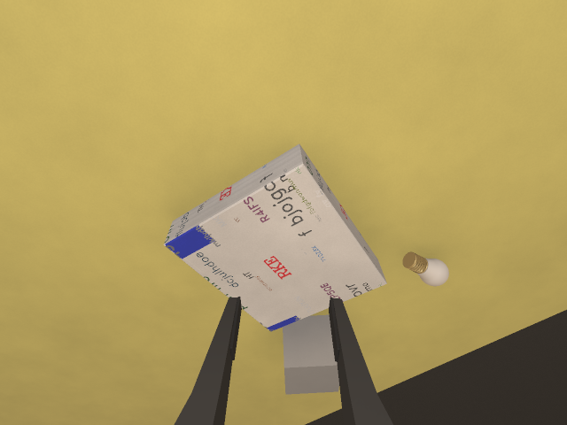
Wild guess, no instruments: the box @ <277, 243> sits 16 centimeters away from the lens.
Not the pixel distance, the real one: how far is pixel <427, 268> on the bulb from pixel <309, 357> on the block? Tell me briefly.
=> That's roughly 11 centimeters.
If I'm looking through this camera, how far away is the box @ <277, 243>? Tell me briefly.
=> I'd estimate 18 centimeters.
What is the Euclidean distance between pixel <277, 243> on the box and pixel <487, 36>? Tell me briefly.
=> ~14 centimeters
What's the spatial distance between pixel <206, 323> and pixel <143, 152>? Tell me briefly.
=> About 16 centimeters apart.
